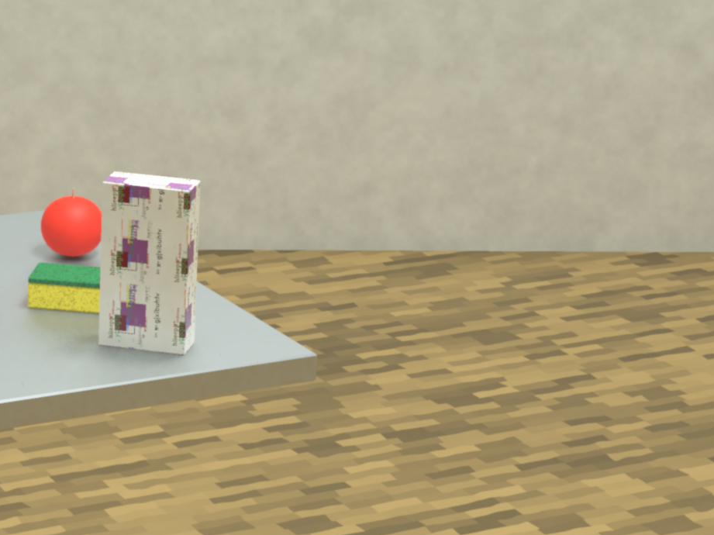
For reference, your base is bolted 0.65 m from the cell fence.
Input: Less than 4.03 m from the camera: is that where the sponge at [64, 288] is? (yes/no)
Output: Yes
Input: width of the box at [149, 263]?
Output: Approximately 0.1 m.
